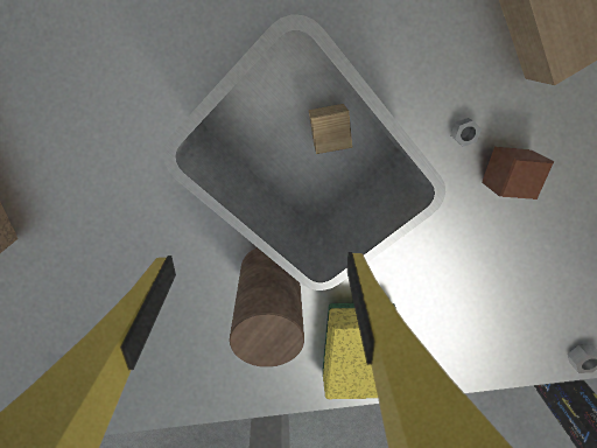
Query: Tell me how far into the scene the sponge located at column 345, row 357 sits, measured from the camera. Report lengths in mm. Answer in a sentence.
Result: The distance from the camera to the sponge located at column 345, row 357 is 323 millimeters.
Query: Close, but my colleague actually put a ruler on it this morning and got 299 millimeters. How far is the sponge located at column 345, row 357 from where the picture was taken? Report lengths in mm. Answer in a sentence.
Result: The sponge located at column 345, row 357 is at a depth of 299 millimeters.
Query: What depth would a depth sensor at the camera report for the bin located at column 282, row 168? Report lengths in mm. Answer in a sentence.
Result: The depth of the bin located at column 282, row 168 is 246 millimeters.
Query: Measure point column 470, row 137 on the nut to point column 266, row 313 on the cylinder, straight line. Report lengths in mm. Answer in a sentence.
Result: Measured point to point, point column 470, row 137 on the nut and point column 266, row 313 on the cylinder are 172 millimeters apart.
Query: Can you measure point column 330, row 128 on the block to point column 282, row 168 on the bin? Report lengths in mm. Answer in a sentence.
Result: As the crow flies, point column 330, row 128 on the block to point column 282, row 168 on the bin is 48 millimeters.
